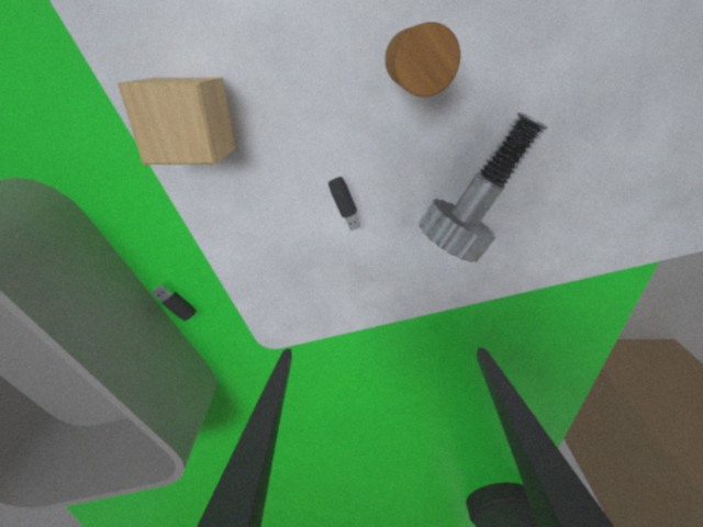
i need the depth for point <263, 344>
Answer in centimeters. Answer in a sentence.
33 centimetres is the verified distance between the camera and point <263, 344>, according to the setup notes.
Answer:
It's 33 centimetres.
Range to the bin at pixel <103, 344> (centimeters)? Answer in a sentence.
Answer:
The depth is 24.4 centimetres.
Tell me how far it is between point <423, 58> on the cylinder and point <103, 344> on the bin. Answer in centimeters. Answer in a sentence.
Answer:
It comes to 26.8 centimetres.
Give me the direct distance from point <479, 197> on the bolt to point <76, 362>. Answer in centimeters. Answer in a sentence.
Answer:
It comes to 27.7 centimetres.
